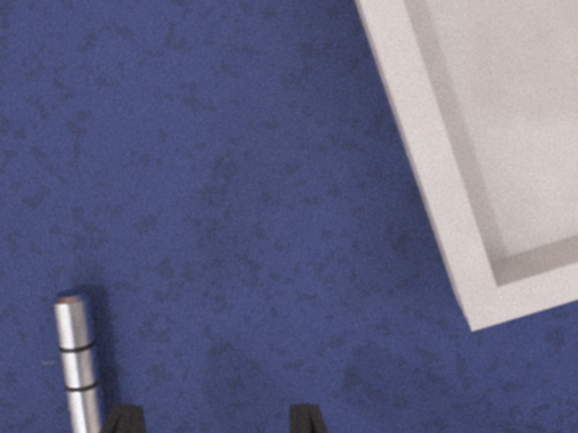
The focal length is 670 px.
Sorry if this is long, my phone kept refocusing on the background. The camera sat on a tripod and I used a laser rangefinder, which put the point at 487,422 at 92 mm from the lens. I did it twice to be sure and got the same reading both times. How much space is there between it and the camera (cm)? The depth of the point at 487,422 is 9.2 centimeters.
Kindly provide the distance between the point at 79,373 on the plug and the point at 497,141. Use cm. A straight line from the point at 79,373 on the plug to the point at 497,141 would be 6.1 centimeters long.
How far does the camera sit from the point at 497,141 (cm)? The point at 497,141 sits 8.1 centimeters from the camera.
